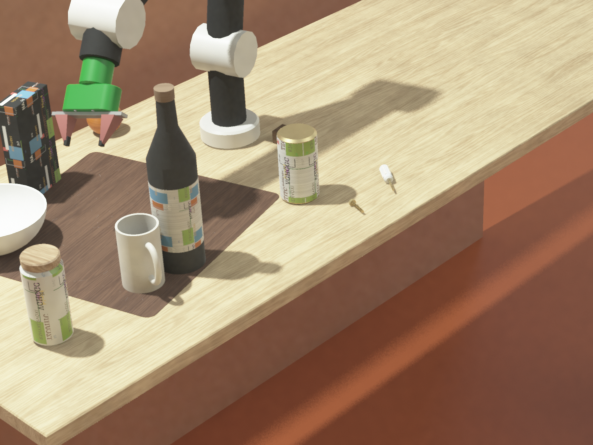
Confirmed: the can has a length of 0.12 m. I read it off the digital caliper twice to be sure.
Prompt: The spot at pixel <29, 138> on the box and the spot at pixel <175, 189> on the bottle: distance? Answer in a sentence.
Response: It comes to 0.33 m.

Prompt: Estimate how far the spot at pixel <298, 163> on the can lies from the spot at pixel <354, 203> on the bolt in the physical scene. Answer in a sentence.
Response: I get 0.1 m.

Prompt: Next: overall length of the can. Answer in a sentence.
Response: It's 0.12 m long.

